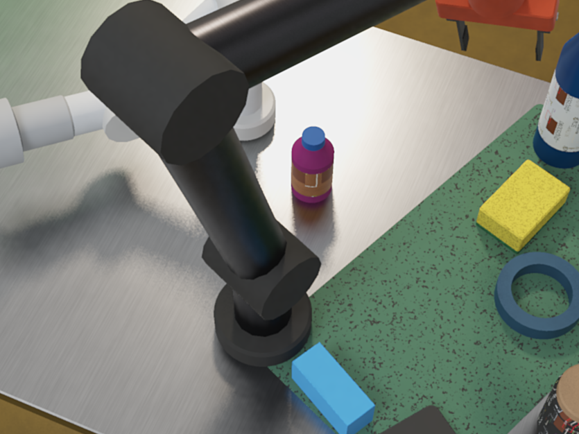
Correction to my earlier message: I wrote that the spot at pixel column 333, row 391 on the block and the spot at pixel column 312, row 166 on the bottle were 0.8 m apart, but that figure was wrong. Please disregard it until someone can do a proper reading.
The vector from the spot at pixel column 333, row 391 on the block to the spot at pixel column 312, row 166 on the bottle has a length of 0.3 m.
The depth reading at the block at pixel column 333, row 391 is 1.3 m.
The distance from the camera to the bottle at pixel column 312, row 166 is 1.5 m.
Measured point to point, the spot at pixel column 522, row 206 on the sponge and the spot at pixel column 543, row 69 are 1.4 m apart.
